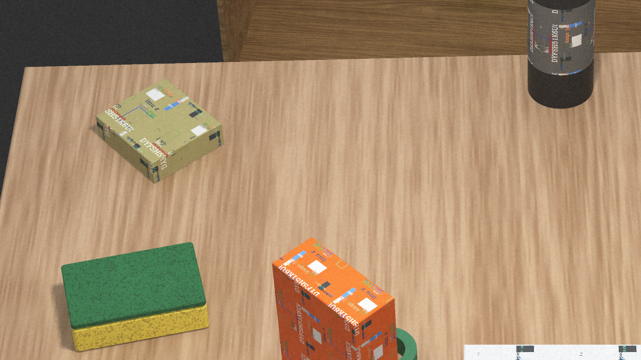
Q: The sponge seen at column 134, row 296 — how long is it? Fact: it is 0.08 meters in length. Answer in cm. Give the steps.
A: Physical size ≈ 8.0 cm (your figure)
There's nothing to calculate: the length is 8.0 cm.
